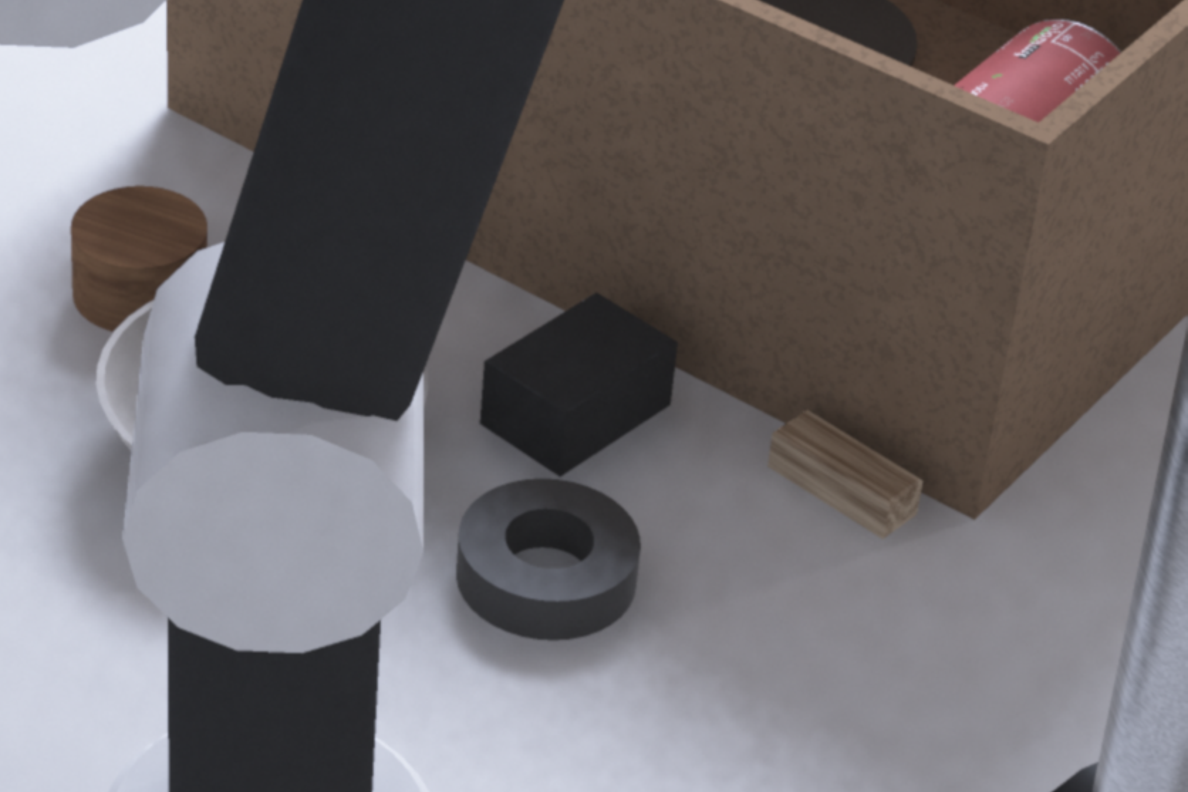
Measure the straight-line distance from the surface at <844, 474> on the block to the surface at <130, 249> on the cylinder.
28.8 cm

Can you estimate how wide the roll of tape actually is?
6.3 cm

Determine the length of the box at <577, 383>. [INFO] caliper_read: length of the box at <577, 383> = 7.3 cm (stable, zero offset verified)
7.3 cm

